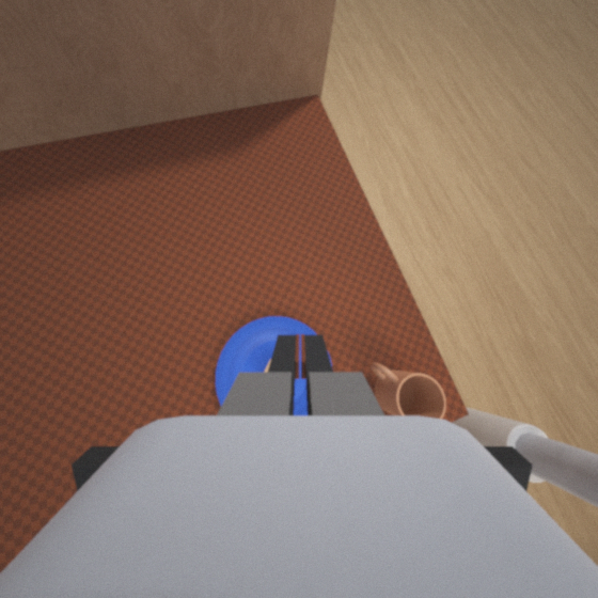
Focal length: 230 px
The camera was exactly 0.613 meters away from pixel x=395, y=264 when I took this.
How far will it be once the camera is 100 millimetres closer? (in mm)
513 millimetres
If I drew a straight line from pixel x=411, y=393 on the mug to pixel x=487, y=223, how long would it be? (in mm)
Approximately 1924 millimetres
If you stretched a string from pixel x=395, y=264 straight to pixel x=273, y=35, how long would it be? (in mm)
Approximately 658 millimetres
